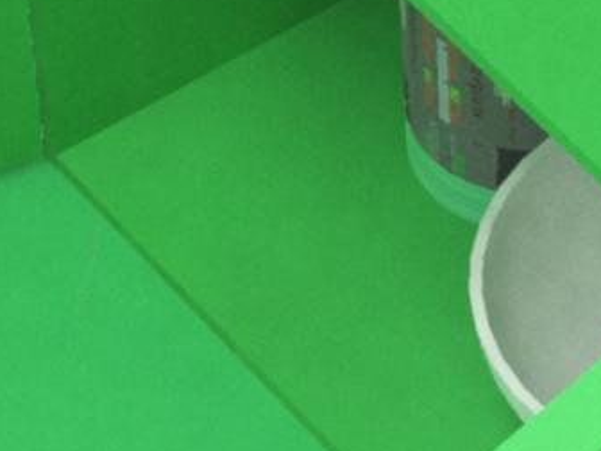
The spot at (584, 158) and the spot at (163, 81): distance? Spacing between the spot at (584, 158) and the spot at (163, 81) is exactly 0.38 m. 0.38 m
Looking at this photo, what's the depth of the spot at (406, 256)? 1.85 m
